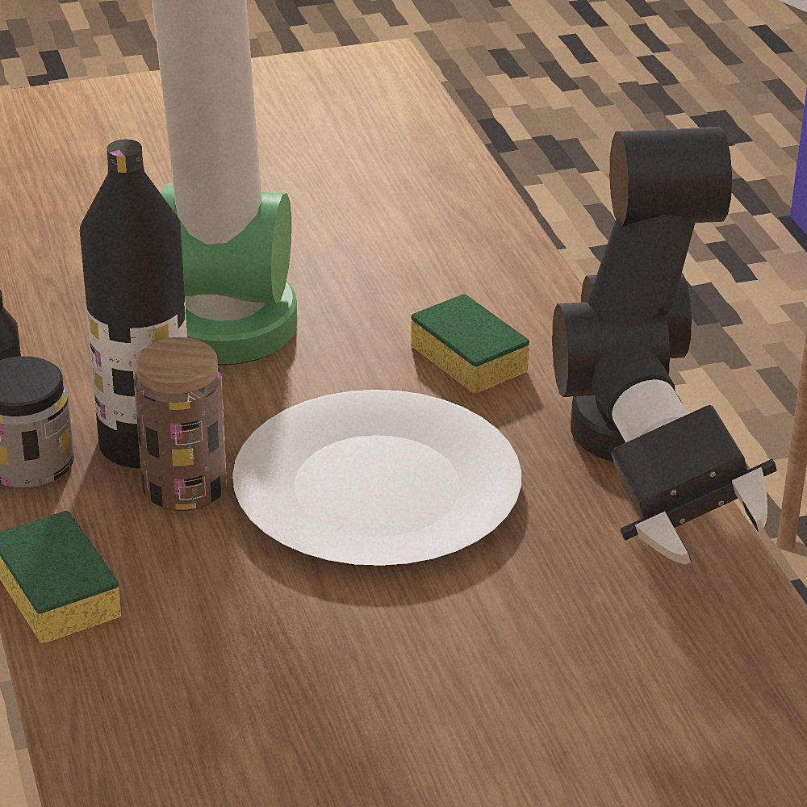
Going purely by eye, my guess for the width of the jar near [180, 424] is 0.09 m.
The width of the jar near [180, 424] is 0.08 m.
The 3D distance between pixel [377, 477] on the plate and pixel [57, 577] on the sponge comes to 0.33 m.
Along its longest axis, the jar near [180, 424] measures 0.16 m.
